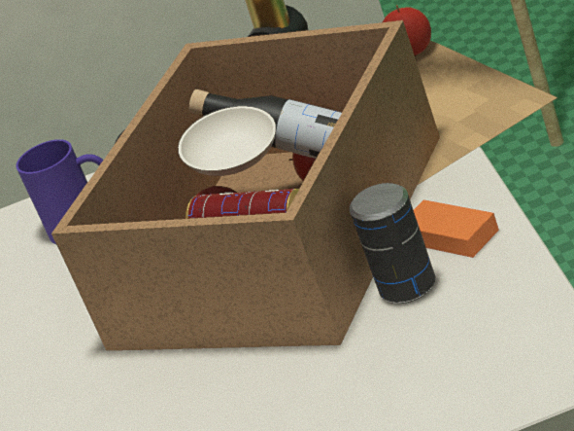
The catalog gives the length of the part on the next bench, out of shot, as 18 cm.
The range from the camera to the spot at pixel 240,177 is 233 cm.
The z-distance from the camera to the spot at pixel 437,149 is 224 cm.
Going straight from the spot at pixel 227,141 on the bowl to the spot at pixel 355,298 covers 27 cm.
